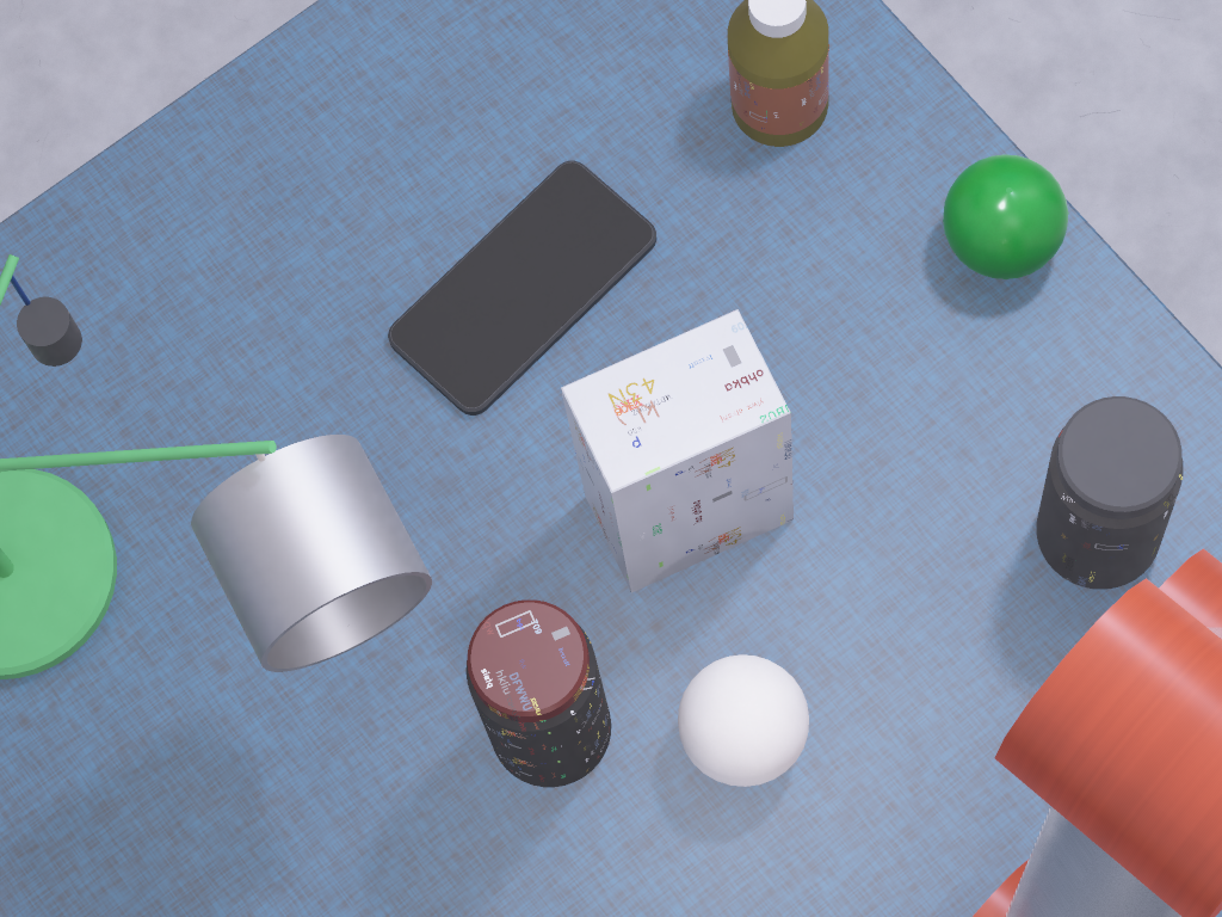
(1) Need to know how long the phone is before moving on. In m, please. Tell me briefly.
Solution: I'd say 0.15 meters.
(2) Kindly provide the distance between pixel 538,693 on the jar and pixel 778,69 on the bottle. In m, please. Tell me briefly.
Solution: 0.38 meters or so.
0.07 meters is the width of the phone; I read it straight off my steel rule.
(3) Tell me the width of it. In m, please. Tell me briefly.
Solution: It's 0.07 meters, as stated.
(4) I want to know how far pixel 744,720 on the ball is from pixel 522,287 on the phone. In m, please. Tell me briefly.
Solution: It comes to 0.28 meters.
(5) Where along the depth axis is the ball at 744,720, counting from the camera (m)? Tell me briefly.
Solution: It's 1.42 meters away.
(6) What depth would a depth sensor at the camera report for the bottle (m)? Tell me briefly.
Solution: It's 1.51 meters away.
